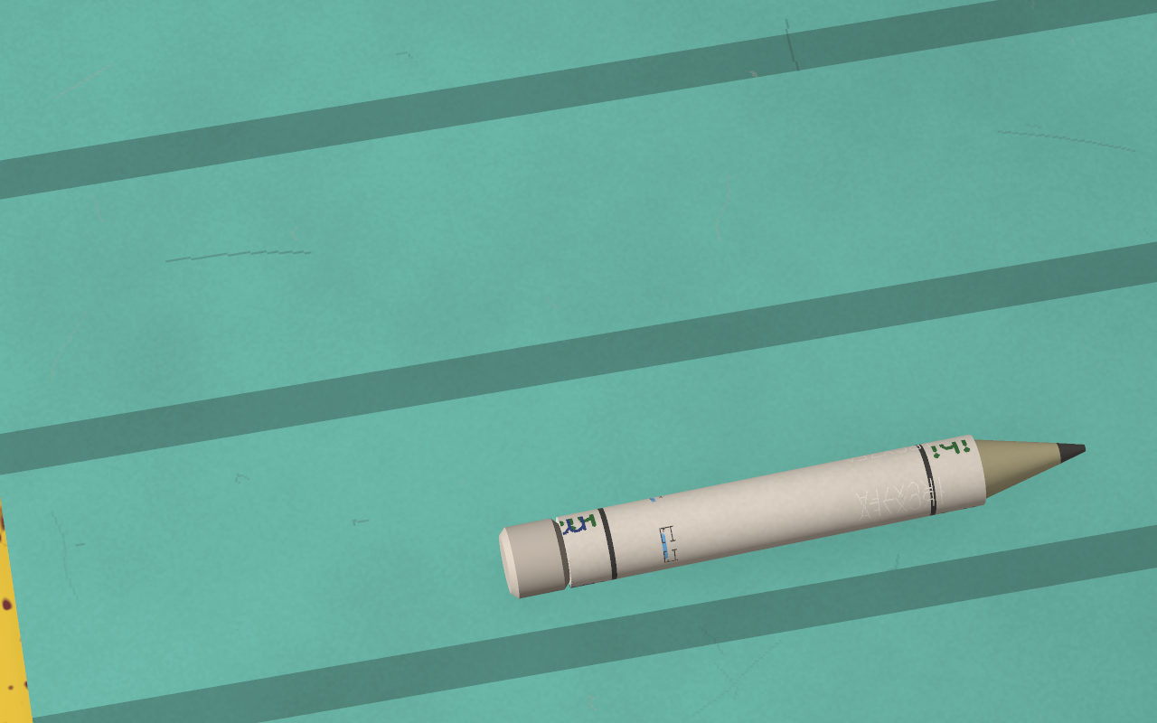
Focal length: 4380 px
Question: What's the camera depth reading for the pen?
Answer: Its depth is about 656 millimetres.

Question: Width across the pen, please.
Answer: roughly 11 millimetres

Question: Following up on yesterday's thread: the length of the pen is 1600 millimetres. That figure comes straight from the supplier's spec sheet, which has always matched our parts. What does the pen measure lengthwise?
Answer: About 91 millimetres, going by the photo. Is 1600 millimetres a typo?

